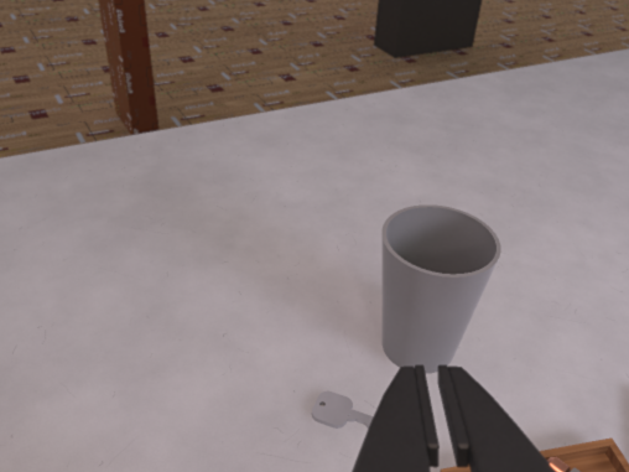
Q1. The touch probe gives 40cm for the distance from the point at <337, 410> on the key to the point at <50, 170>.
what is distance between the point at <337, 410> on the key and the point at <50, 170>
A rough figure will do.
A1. Straight line: 40cm.

